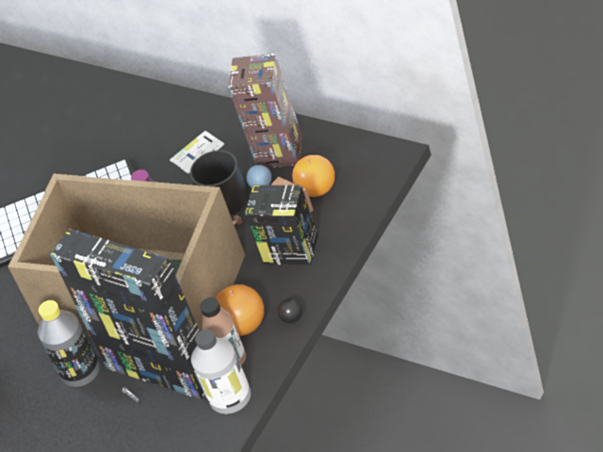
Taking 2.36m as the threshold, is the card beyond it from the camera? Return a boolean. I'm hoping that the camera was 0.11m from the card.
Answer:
true
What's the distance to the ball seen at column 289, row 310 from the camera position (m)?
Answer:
3.12m.
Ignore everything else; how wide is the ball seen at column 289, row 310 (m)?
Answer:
I'd estimate 0.04m.
